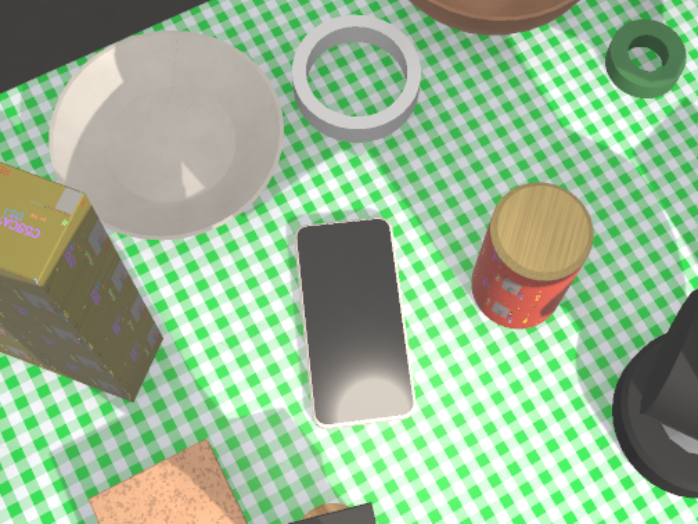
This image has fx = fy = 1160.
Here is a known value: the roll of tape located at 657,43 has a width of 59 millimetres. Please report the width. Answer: 59 millimetres.
